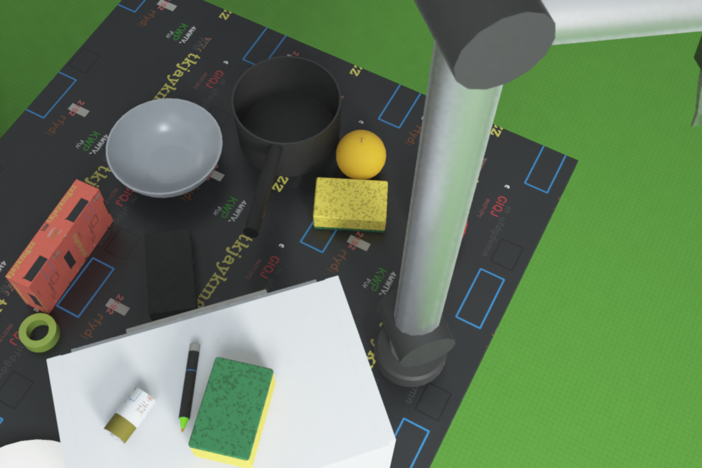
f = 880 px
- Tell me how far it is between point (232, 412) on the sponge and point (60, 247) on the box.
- 51.3cm.
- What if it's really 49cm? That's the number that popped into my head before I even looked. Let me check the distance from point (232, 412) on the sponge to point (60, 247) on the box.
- 51.3cm.
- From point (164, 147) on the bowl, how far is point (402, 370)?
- 53.8cm.
